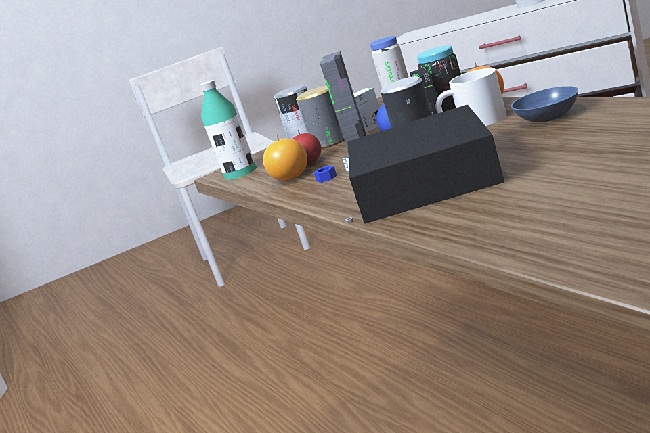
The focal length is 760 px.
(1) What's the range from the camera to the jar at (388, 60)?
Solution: 5.3 ft
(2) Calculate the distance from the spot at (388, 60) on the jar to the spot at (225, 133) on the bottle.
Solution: 1.3 ft
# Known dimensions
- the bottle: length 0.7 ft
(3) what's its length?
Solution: 0.7 ft
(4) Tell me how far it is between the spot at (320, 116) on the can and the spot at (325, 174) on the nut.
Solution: 0.8 ft
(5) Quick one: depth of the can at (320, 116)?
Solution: 5.4 ft
